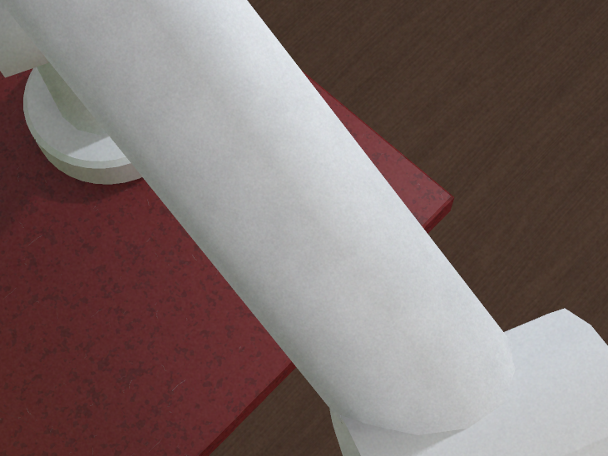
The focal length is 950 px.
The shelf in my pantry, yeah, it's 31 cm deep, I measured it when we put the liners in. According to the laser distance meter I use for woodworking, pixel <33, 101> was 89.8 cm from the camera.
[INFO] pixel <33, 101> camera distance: 89.8 cm.
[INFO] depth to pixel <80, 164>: 87.6 cm.
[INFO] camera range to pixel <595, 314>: 205.4 cm.
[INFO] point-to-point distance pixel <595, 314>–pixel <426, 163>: 50.7 cm.
